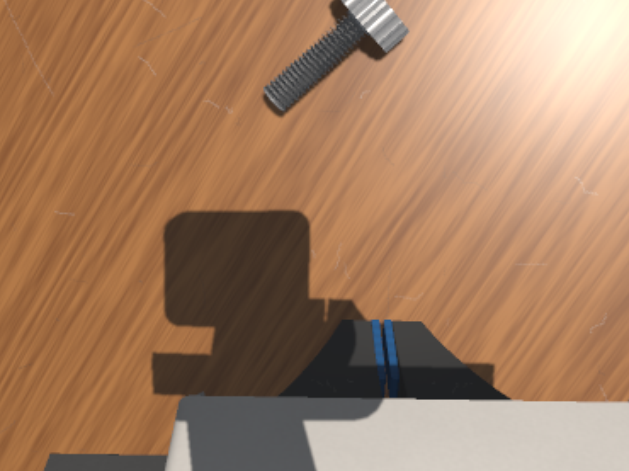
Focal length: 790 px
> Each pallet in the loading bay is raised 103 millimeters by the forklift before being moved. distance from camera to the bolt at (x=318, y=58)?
277 millimeters
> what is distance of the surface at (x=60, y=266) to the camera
326 millimeters
